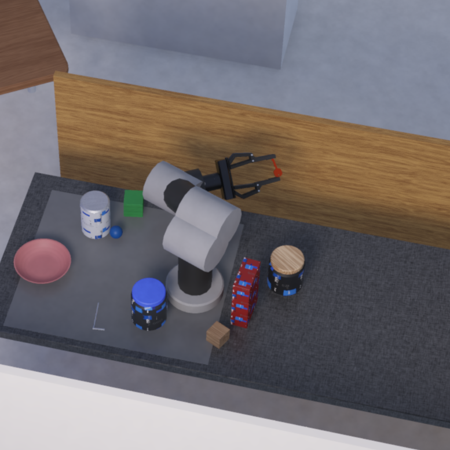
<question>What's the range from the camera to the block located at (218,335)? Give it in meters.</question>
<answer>3.76 m.</answer>
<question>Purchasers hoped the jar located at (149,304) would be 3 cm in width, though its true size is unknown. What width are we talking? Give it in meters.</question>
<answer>0.08 m.</answer>
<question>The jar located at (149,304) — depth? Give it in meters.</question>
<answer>3.73 m.</answer>
